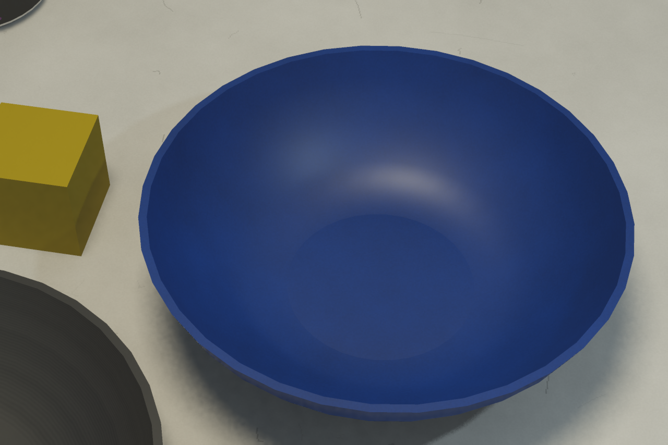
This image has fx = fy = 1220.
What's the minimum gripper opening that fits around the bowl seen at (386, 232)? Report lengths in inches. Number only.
6.8
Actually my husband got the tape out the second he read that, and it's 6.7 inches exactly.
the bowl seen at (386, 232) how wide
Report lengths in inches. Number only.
6.7
